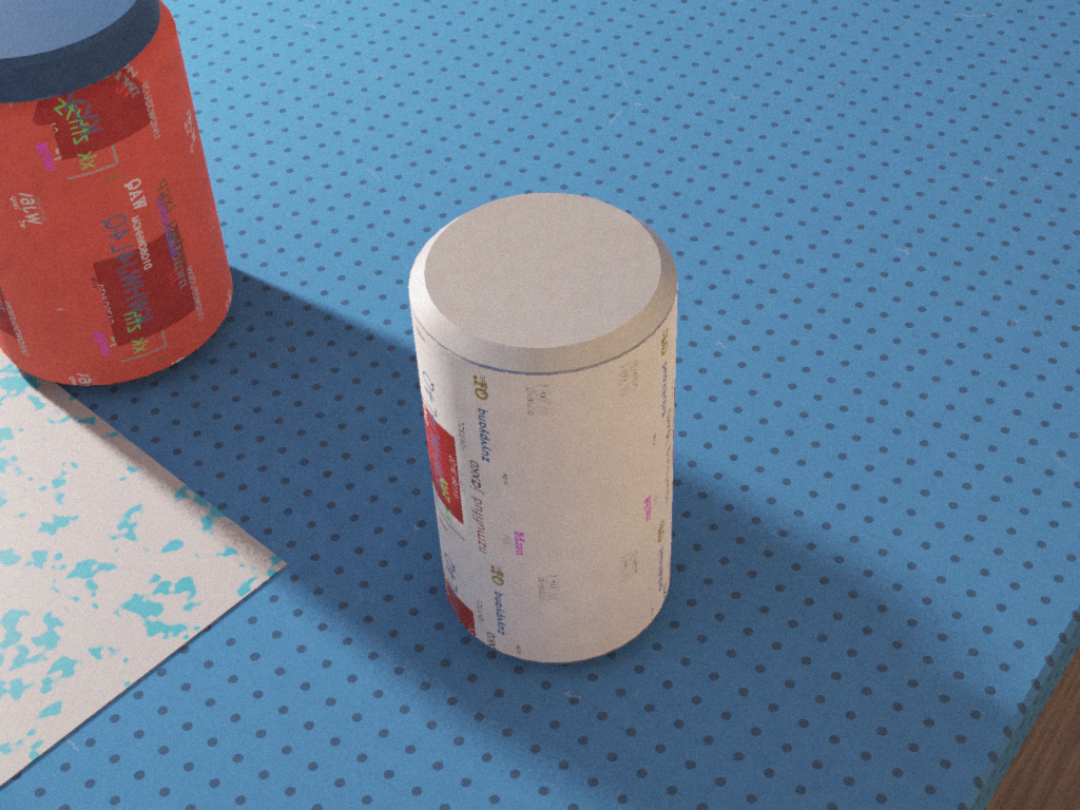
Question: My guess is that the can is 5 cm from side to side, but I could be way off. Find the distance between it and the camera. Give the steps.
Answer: Real size ≈ 6.3 cm
Edge pixels: (426, 428), (673, 428)
Apparent size = 673 − 426 = 247 px
Focal length ≈ 1700 px
Distance from the camera = focal length × real size ÷ apparent size = 1700 × 6.3 ÷ 247 = 43.4 cm
